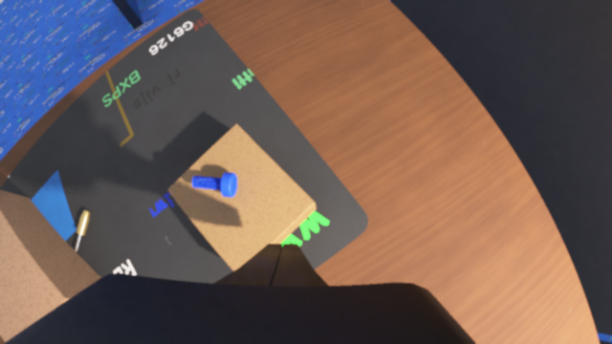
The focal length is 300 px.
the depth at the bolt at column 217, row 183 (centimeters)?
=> 17.8 centimetres.
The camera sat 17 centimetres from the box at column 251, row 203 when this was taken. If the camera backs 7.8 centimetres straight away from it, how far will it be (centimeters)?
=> 24.8 centimetres.
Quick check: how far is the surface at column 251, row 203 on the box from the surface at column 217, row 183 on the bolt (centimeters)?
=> 2.3 centimetres.
